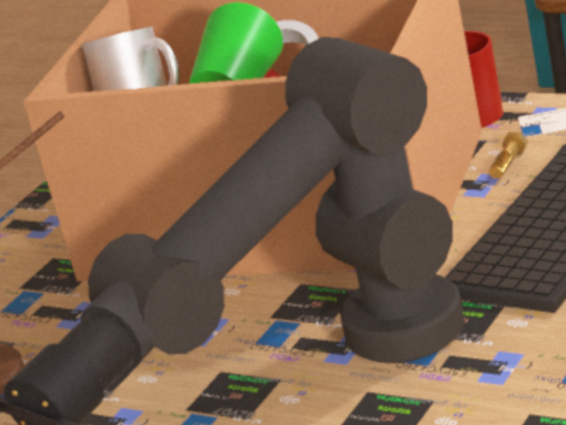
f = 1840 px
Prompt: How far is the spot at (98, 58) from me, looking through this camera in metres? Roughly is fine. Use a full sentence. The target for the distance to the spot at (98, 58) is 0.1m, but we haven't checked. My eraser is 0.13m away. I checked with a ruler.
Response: In camera coordinates, the spot at (98, 58) has a depth of 2m.

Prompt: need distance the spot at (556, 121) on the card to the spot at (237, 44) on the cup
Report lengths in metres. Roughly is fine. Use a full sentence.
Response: The segment joining the spot at (556, 121) on the card and the spot at (237, 44) on the cup has a length of 0.4m.

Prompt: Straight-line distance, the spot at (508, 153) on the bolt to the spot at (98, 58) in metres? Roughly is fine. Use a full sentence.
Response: The segment joining the spot at (508, 153) on the bolt and the spot at (98, 58) has a length of 0.5m.

